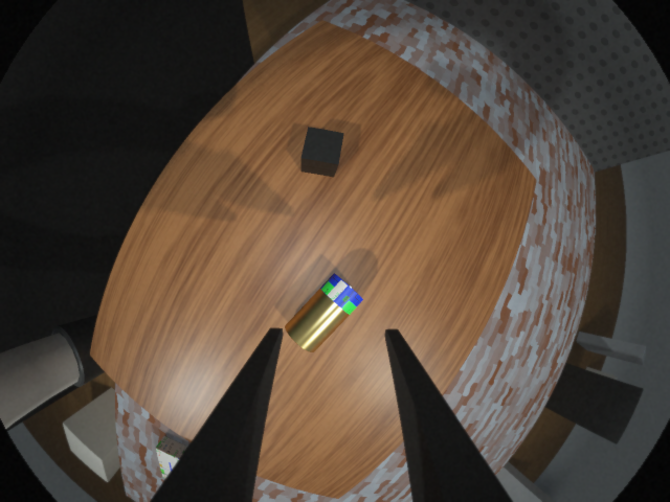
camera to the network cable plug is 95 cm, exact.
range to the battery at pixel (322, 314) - 17 cm
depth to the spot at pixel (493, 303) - 23 cm
